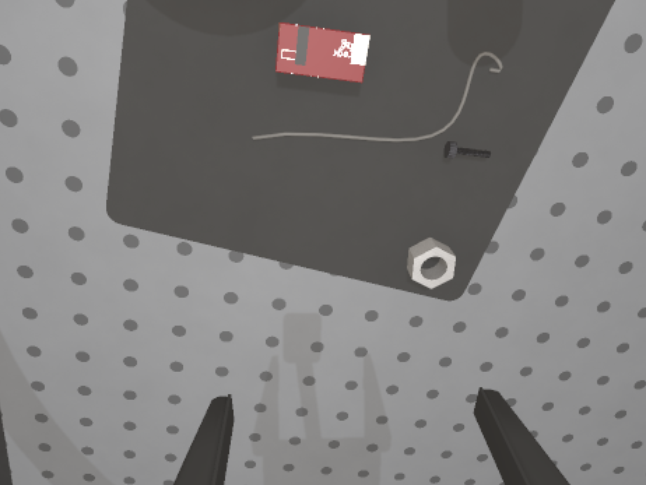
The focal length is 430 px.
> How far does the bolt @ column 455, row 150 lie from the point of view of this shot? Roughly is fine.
around 36 centimetres
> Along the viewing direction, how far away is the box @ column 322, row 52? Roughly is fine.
around 31 centimetres
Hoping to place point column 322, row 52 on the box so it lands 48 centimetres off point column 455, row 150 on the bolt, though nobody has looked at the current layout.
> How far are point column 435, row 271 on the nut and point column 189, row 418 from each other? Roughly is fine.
around 32 centimetres
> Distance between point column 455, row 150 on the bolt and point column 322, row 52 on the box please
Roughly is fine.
around 13 centimetres
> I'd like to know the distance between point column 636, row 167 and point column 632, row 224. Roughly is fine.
around 6 centimetres
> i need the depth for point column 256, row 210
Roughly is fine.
around 39 centimetres
